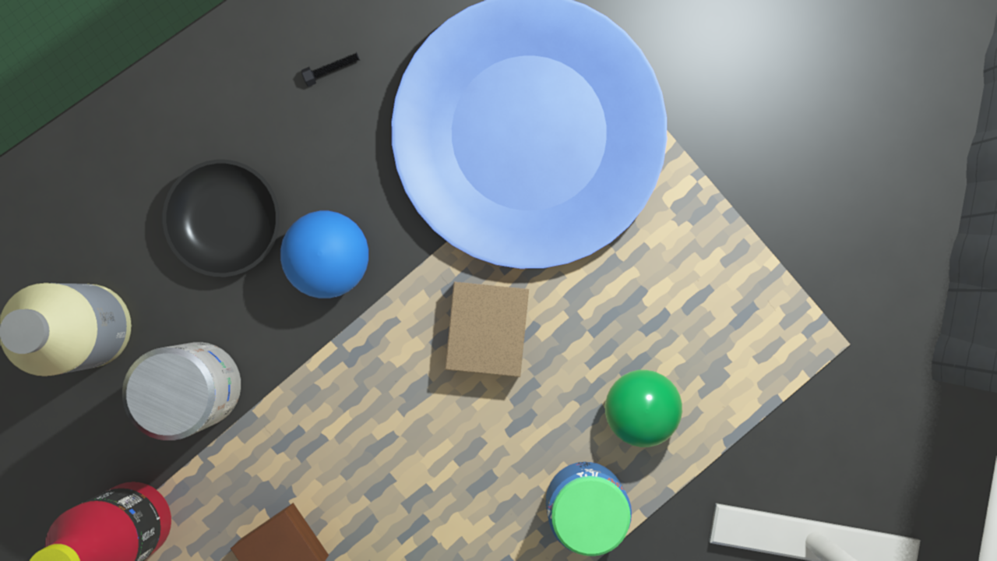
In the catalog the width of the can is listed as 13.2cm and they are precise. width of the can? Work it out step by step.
True span = 13.2 cm, as given
Answer: 13.2 cm
